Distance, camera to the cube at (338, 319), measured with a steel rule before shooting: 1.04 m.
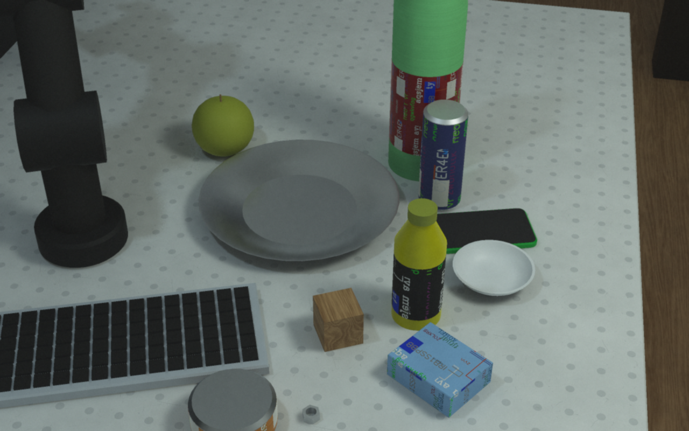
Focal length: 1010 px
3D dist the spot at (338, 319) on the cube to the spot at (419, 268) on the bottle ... 0.099 m
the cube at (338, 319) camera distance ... 1.04 m
